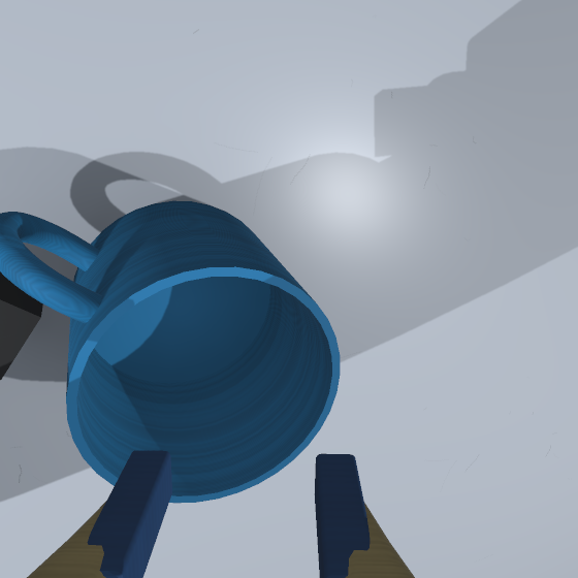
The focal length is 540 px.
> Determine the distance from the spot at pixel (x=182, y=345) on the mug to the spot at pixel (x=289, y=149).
10.1 centimetres.
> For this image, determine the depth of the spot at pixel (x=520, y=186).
28.1 centimetres.
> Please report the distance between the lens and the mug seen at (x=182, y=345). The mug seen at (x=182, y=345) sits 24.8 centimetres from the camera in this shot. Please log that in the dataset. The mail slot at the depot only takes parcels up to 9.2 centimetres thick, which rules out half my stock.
24.8 centimetres.
